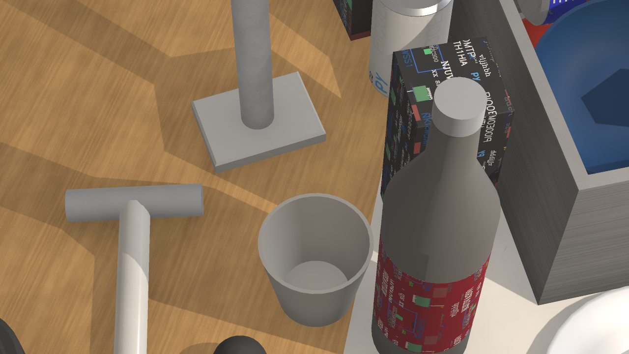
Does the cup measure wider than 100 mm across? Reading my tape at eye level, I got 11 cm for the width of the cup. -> yes
